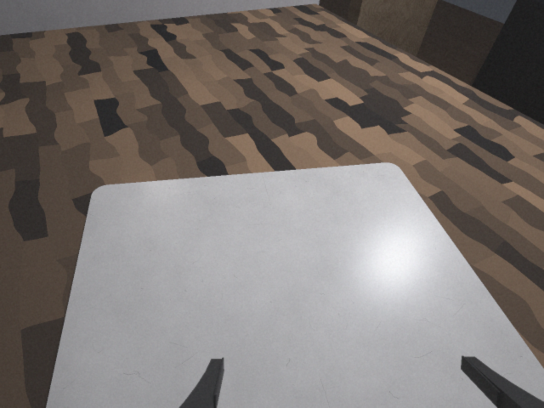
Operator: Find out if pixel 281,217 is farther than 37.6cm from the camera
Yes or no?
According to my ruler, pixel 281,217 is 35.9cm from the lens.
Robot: No
